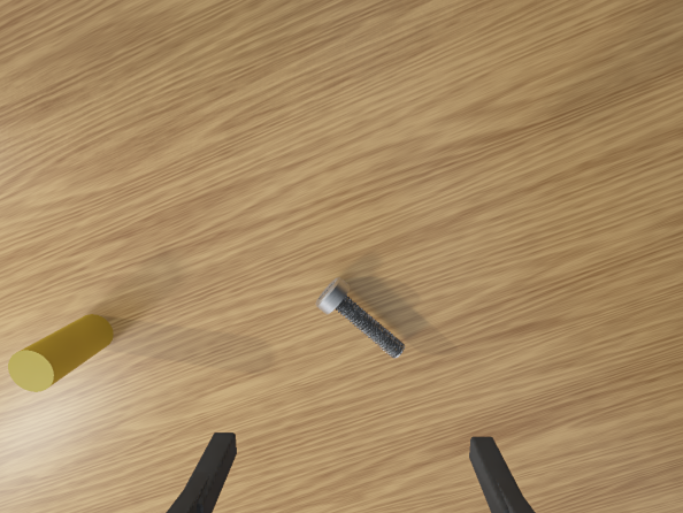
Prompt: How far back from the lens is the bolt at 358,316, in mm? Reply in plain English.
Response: Relative to the camera, the bolt at 358,316 sits at a depth of 235mm.

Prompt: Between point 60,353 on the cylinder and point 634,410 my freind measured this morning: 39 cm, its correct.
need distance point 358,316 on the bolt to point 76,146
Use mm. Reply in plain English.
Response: The Euclidean distance from point 358,316 on the bolt to point 76,146 measures 214mm.

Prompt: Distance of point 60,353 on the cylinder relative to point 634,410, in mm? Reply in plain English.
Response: From point 60,353 on the cylinder to point 634,410 it is 390mm.

